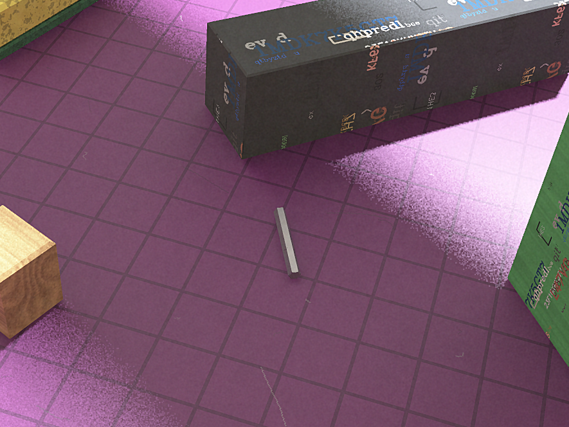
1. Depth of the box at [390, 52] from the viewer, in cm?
40.8 cm.
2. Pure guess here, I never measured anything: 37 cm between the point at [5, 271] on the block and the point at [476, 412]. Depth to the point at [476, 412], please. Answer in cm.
33 cm.
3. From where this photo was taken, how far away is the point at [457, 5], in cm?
43 cm.
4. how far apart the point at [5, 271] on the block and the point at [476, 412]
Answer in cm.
16.7 cm.
